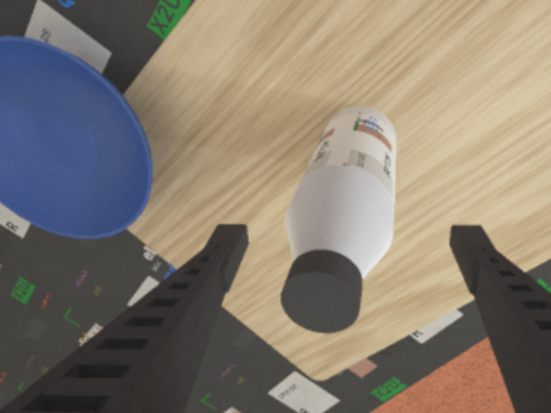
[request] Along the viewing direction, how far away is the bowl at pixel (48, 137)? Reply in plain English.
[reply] Seen from the camera, the bowl at pixel (48, 137) lies at a depth of 35.4 cm.
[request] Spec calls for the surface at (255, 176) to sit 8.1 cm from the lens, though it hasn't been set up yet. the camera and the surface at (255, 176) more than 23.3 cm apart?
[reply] yes
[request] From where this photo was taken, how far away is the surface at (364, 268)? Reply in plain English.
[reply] The camera is separated from the surface at (364, 268) by 16.5 cm.
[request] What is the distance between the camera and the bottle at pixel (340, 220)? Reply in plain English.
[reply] The bottle at pixel (340, 220) has a depth from the camera of 16.5 cm.
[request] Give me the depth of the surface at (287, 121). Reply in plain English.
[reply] The depth of the surface at (287, 121) is 28.9 cm.
